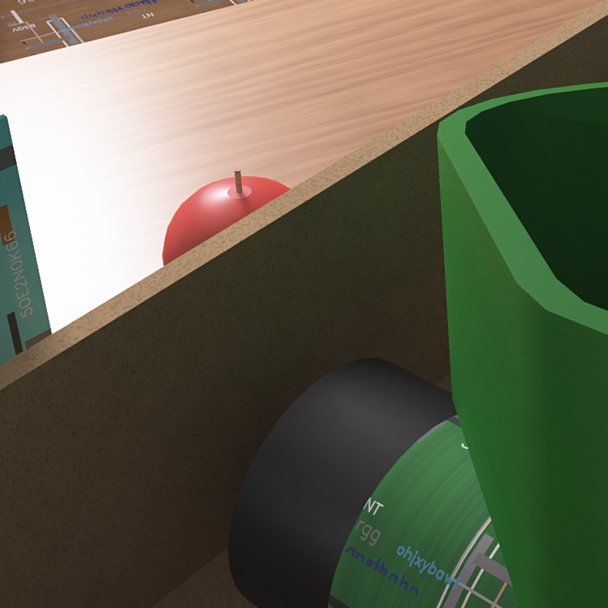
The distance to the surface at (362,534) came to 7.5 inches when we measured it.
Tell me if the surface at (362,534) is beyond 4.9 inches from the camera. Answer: Yes
